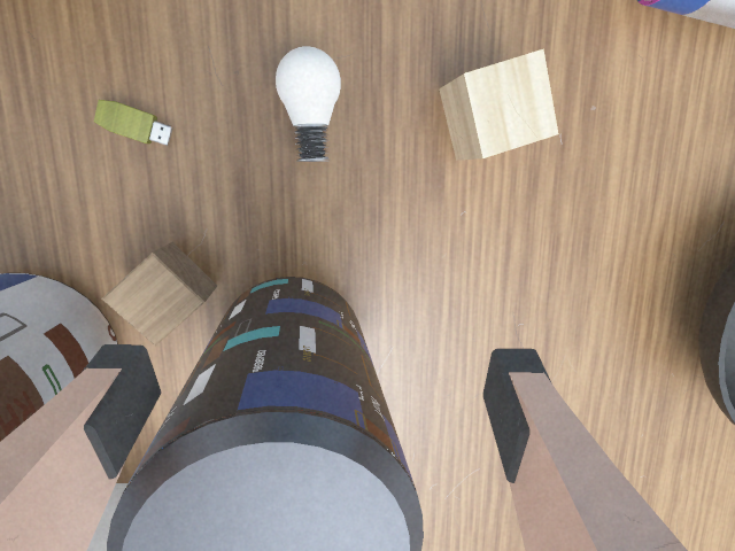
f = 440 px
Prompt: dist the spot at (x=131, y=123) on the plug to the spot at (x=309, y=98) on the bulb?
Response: 7.2 centimetres

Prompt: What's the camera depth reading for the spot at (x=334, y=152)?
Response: 19 centimetres

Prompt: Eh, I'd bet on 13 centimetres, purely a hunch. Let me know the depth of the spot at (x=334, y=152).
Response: 19 centimetres

